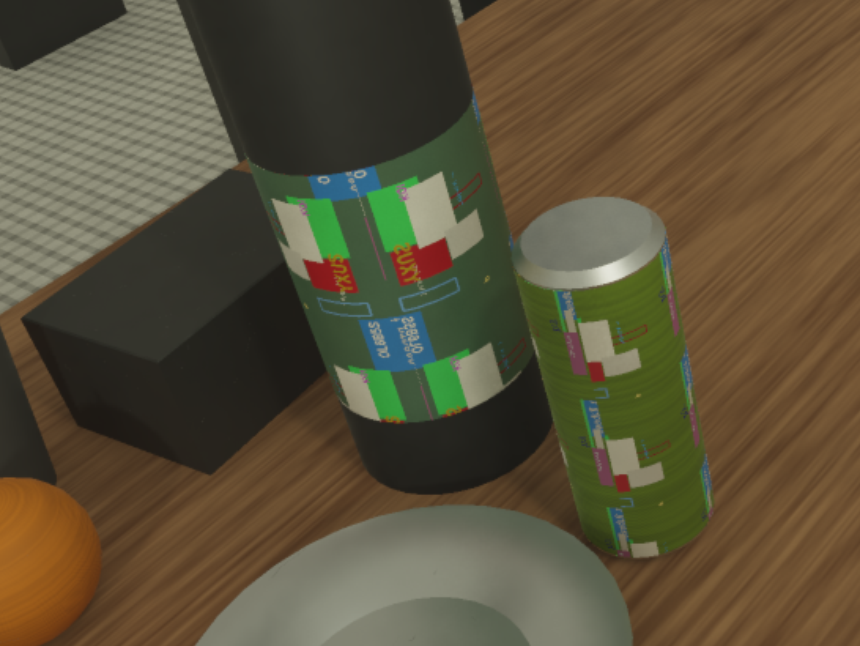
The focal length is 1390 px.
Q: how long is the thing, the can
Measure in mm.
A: 138 millimetres
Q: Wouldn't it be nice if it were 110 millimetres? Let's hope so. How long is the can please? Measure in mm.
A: 138 millimetres
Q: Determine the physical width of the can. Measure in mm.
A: 51 millimetres
